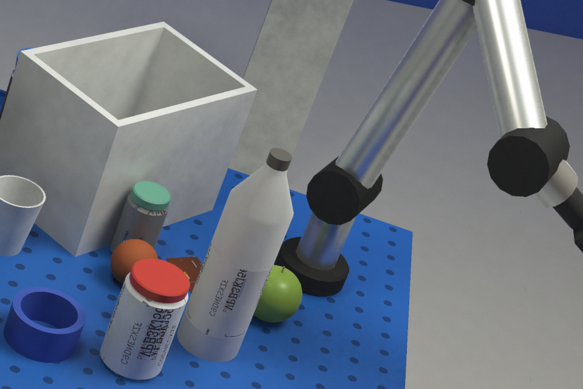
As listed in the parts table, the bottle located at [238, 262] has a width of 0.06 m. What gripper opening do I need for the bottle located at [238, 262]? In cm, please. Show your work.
Actual span ~ 6.0 cm, as given
No estimate is needed, so the answer is 6.0 cm.
